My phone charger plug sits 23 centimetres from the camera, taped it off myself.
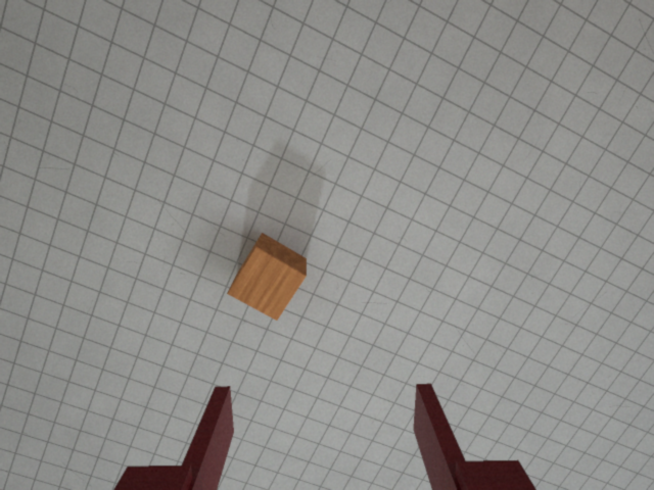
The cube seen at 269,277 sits 30 centimetres from the camera.
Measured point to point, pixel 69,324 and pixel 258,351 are 17 centimetres apart.
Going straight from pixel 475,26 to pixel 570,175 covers 15.1 centimetres.
